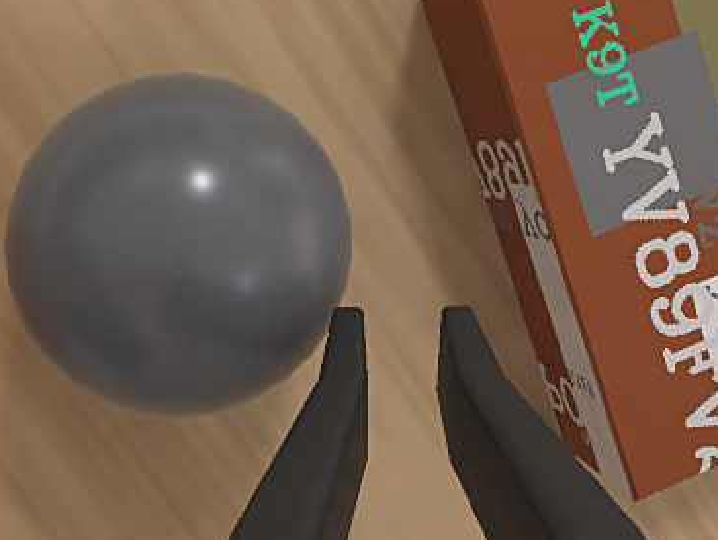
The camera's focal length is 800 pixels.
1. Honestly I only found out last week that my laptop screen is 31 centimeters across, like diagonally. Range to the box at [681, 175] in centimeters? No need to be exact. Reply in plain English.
Estimated at 15 centimeters.
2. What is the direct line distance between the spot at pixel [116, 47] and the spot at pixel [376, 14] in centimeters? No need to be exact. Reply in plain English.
I'd say 5 centimeters.
